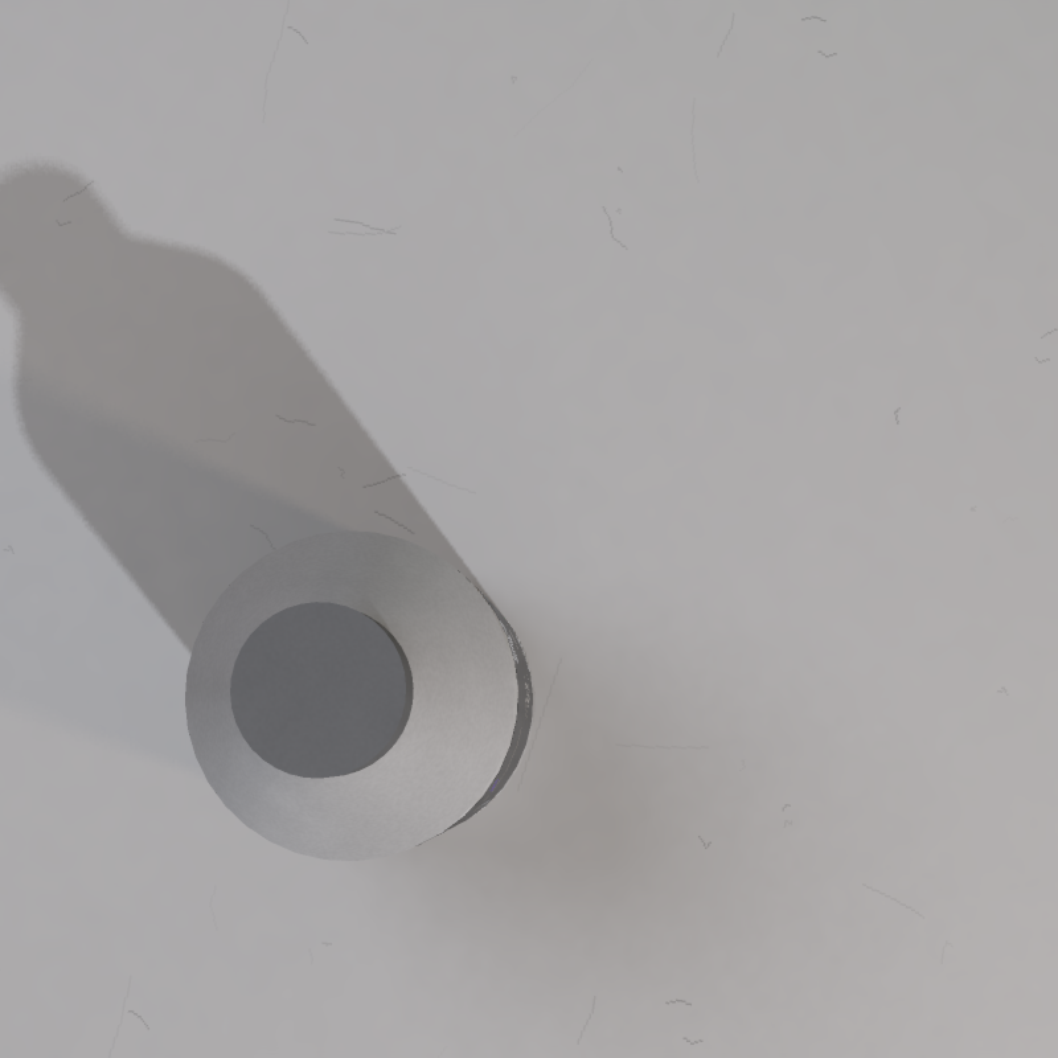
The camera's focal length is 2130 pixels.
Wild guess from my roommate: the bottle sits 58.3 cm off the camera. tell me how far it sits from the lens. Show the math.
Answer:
Real size ≈ 6.3 cm
Opposite edges: (203, 769), (505, 618)
Size in the image = sqrt((505 - 203)^2 + (769 - 618)^2) = 338 px
Distance = focal length * real size / size in the image = 2130 * 6.3 / 338 = 39.7 cm
